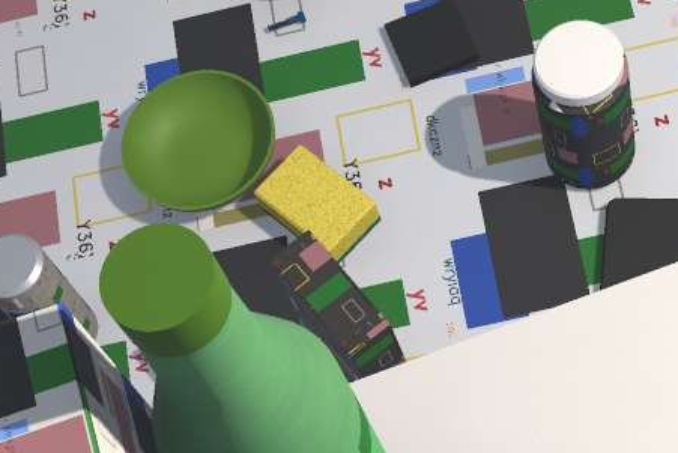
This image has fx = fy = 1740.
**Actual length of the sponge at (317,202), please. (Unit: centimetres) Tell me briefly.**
Approximately 9 centimetres.

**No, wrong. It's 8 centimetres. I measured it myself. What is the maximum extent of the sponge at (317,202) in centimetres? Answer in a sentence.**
It's 8 centimetres long.

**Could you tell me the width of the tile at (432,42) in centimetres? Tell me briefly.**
5 centimetres

